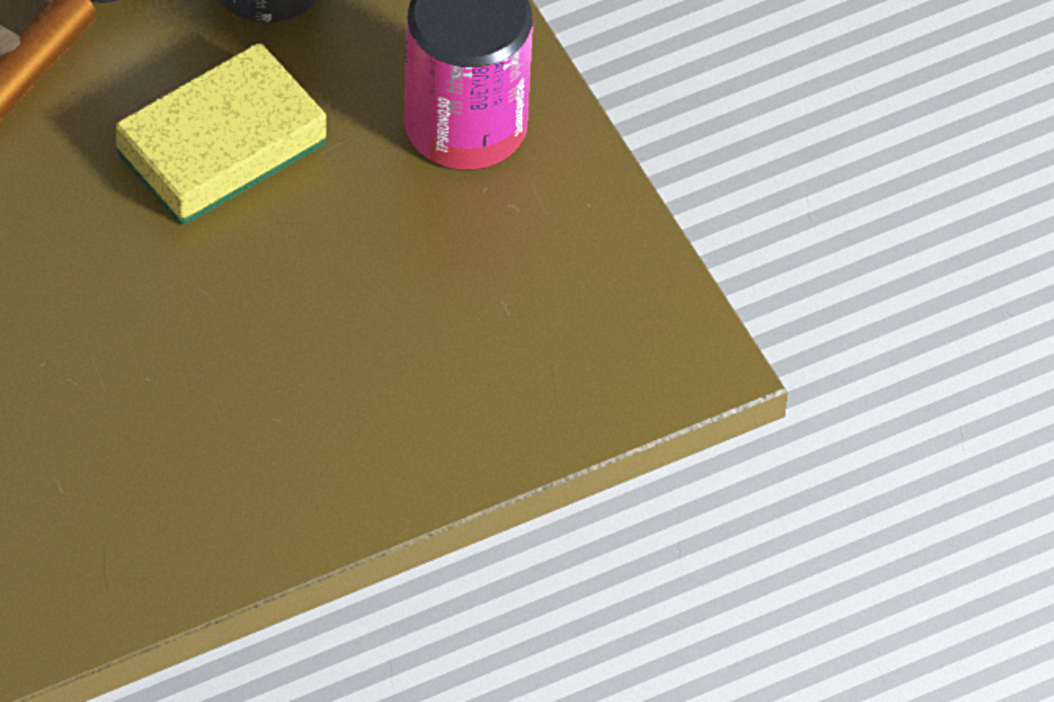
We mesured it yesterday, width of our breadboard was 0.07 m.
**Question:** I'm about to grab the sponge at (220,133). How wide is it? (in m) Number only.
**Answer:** 0.07

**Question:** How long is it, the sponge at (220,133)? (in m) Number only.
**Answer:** 0.11

